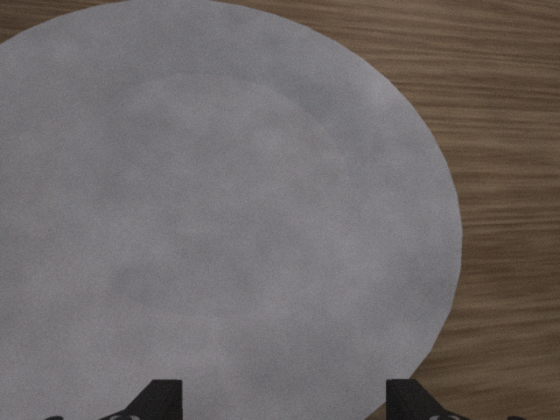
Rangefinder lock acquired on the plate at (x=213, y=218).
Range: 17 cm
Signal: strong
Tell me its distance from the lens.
17 cm.
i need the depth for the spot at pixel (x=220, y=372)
About 13.3 cm.
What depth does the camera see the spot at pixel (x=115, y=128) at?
About 18.4 cm.
